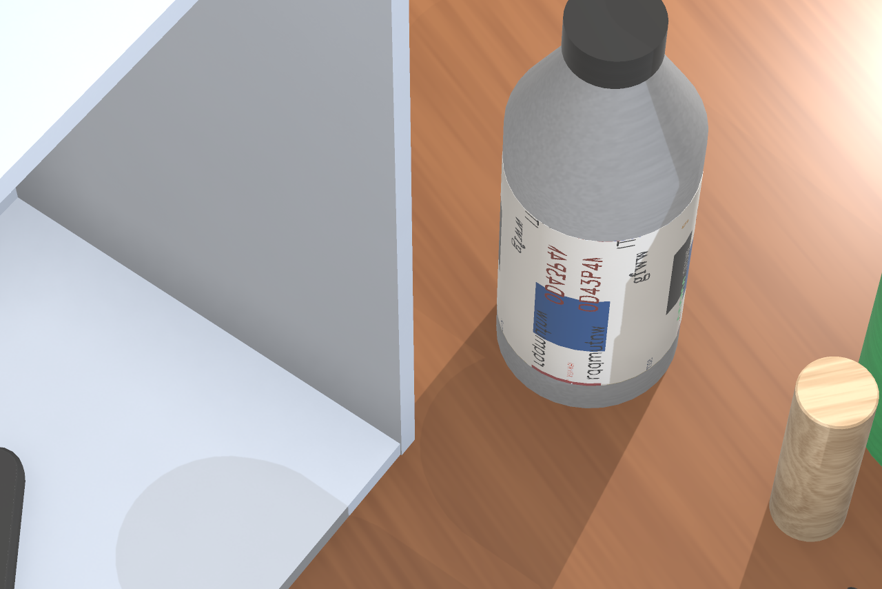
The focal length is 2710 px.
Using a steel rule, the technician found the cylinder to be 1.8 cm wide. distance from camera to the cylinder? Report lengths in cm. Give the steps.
Physical size = 1.8 cm (given)
Endpoints: (784, 439), (862, 459)
Size in pixels = √((862 - 784)² + (459 - 439)²) = 81 px
Distance from the camera = focal length · physical size / size in pixels = 2710 · 1.8 / 81 = 60.2 cm
